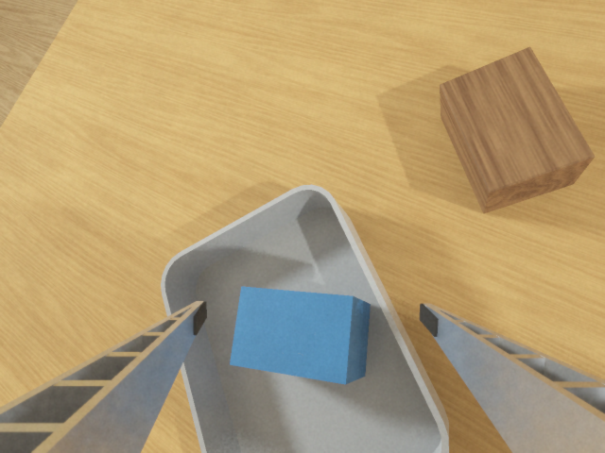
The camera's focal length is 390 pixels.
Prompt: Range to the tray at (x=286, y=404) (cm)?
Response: ~22.7cm.

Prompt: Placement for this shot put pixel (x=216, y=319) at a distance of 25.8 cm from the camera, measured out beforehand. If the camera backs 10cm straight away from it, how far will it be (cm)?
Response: 35.8cm.

